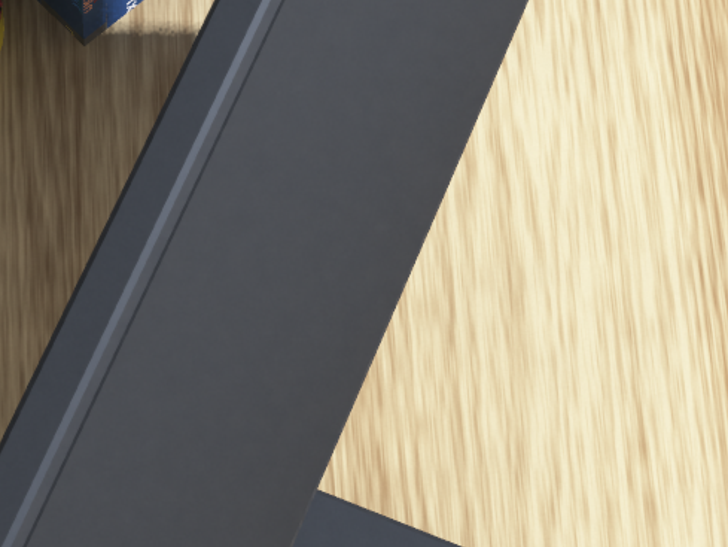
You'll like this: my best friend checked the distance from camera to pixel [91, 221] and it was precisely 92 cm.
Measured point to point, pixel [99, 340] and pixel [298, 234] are 14.9 cm apart.
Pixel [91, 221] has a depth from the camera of 92 cm.
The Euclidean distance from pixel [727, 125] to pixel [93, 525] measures 49 cm.
